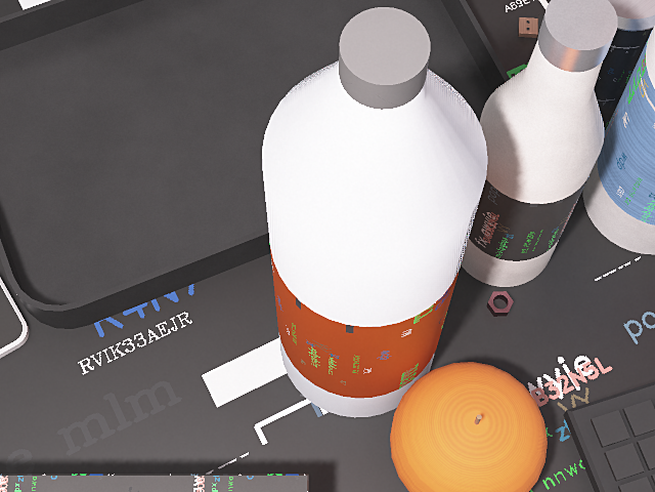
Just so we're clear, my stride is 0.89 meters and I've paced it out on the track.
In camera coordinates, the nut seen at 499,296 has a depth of 0.68 meters.
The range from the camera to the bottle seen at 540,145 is 0.55 meters.
